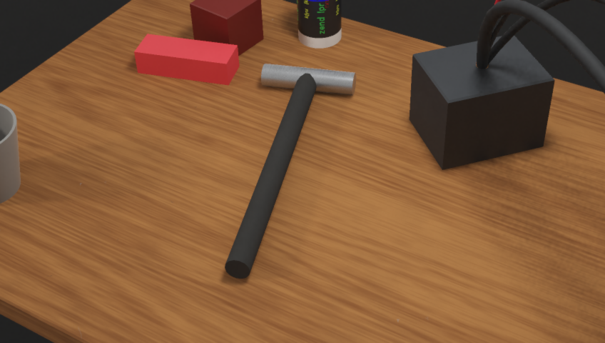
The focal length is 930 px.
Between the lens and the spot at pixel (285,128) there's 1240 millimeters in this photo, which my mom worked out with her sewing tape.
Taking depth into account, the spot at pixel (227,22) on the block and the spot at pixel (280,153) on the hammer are 276 millimeters apart.
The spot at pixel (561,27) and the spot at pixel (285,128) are 443 millimeters apart.
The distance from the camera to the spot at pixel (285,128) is 1240 millimeters.
